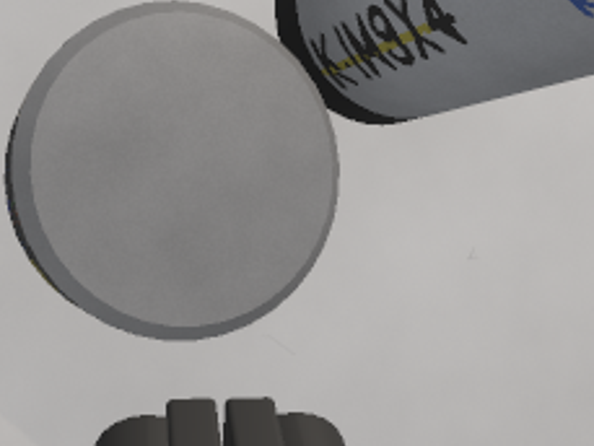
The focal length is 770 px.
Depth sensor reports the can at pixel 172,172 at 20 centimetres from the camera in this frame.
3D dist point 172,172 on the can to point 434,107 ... 8.3 centimetres
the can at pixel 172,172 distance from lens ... 20 centimetres
